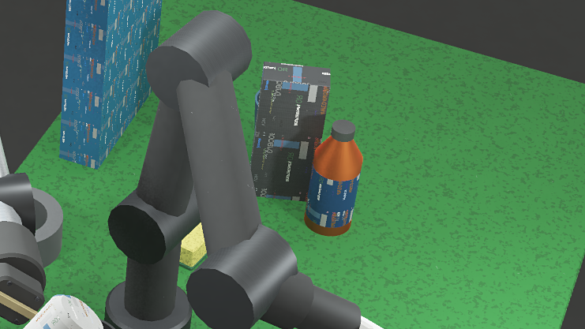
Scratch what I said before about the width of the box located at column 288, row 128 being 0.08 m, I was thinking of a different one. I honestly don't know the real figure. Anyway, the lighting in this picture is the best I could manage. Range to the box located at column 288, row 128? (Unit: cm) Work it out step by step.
Real span ≈ 8.6 cm
Opposite edges: (255, 127), (321, 136)
Span in pixels = √((321 - 255)² + (136 - 127)²) = 67 px
Focal length ≈ 1810 px
Depth = focal length · real span / span in pixels = 1810 · 8.6 / 67 = 232.3 cm
